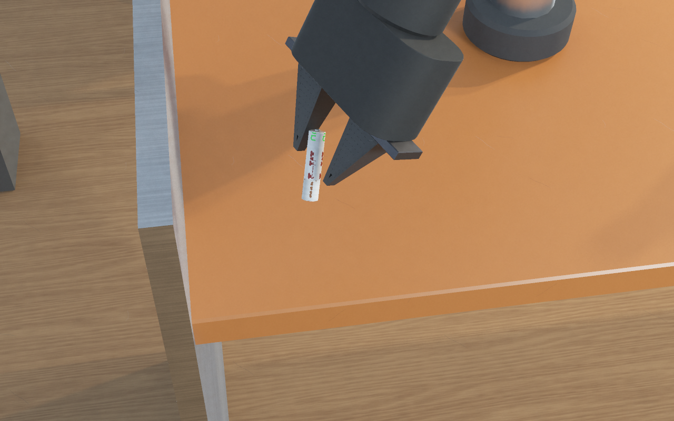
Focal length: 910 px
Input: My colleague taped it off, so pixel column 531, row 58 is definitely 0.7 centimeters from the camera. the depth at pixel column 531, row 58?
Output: I think there's been a mix-up: it looks like 79.6 centimeters, not 0.7 centimeters.
